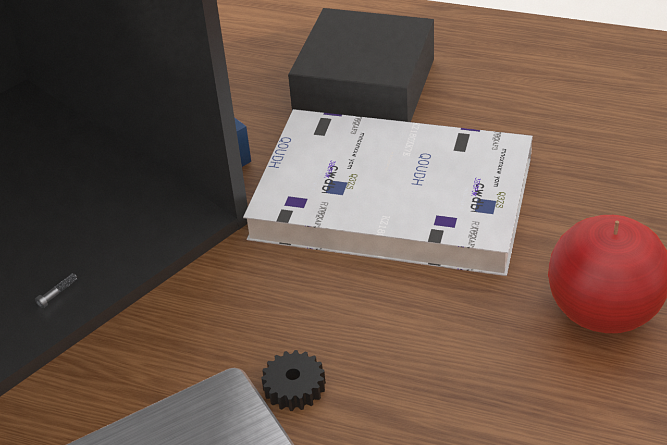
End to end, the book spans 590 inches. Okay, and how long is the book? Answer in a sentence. About 7.8 inches, going by the photo. Is 590 inches a typo?
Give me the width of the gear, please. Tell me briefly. Somewhere near 1.6 inches.
